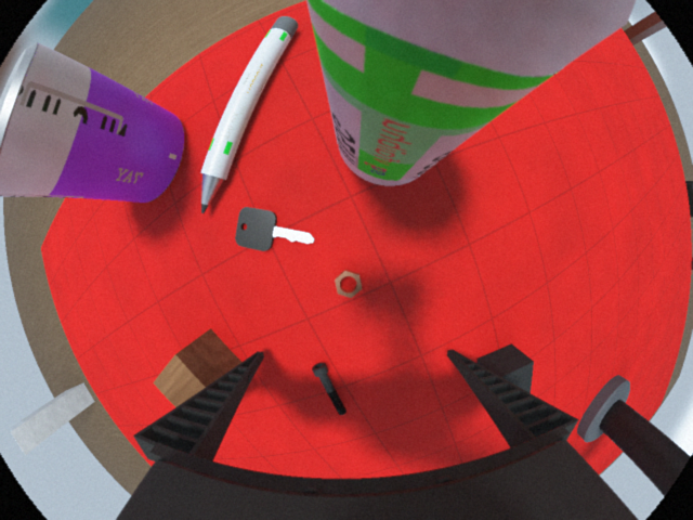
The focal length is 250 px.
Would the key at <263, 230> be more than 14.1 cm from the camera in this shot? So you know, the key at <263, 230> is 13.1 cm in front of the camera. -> No.
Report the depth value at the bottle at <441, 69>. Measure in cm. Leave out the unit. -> 2.7
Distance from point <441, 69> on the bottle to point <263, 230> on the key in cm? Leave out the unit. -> 12.1
